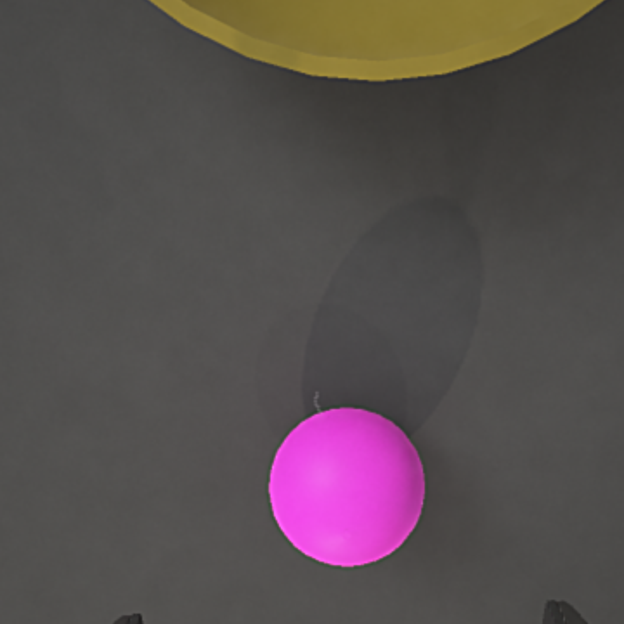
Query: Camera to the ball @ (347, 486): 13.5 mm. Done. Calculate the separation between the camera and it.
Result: I think there's been a mix-up: it looks like 13.5 cm, not 13.5 mm.
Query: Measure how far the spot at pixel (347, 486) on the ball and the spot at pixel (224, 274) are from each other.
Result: About 6.2 cm
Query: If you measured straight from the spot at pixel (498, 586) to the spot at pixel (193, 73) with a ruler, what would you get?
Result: About 17.2 cm
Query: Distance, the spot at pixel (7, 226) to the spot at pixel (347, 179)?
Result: About 8.5 cm
